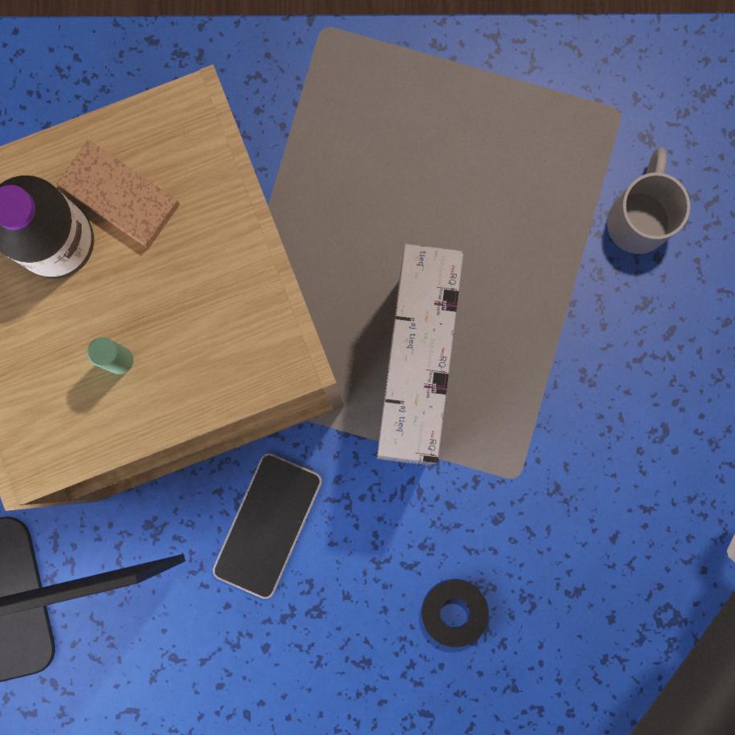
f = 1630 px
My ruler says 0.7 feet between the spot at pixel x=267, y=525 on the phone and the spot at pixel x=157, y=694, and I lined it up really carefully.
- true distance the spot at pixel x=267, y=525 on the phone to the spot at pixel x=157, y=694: 0.7 feet
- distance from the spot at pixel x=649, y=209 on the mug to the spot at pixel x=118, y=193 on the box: 2.2 feet
